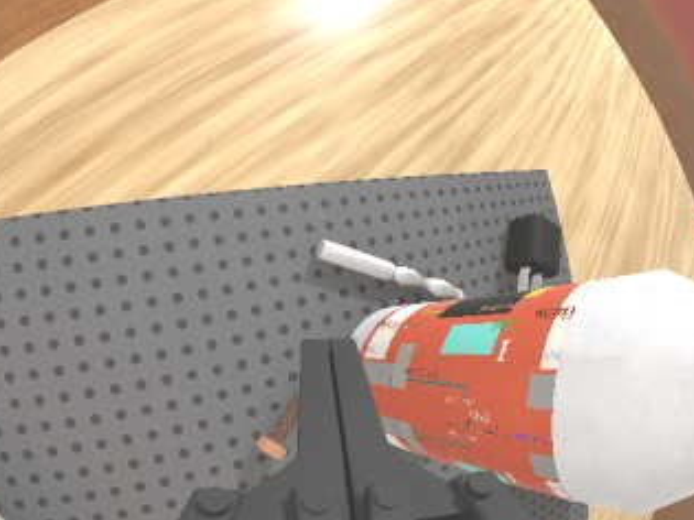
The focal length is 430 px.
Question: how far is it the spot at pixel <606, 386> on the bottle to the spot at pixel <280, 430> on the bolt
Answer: Roughly 12 centimetres.

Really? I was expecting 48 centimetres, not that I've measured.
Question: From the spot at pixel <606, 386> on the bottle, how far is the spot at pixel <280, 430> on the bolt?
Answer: Roughly 12 centimetres.

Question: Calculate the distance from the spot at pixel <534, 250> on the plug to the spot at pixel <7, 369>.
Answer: Roughly 26 centimetres.

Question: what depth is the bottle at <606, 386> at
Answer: Roughly 8 centimetres.

